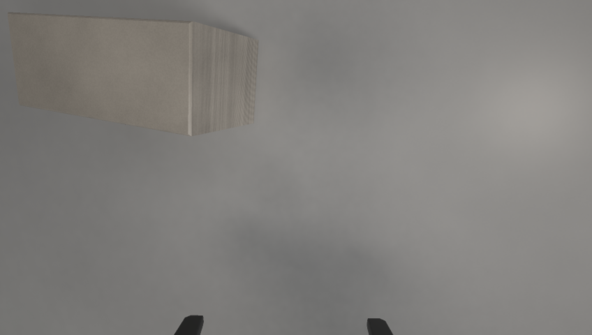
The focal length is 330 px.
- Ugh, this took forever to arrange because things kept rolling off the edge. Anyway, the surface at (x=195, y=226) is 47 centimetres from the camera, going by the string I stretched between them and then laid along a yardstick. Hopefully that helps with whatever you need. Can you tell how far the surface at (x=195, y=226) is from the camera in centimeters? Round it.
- Depth: 47 centimetres.
